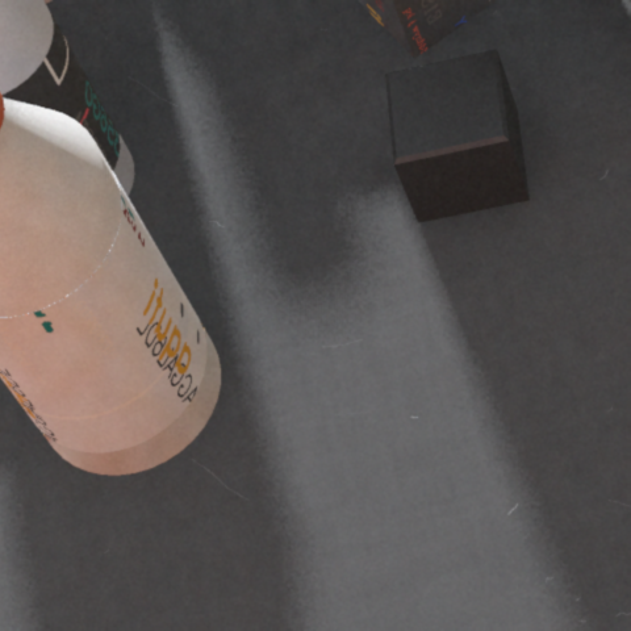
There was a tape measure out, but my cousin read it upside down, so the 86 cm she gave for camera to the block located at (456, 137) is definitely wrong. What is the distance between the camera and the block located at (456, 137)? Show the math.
Real size ≈ 4.1 cm
Opposite edges: (392, 149), (518, 123)
Size in pixels = √((518 − 392)² + (149 − 123)²) = 129 px
Focal length ≈ 2390 px
Distance = focal length × real size ÷ size in pixels = 2390 × 4.1 ÷ 129 = 76.0 cm
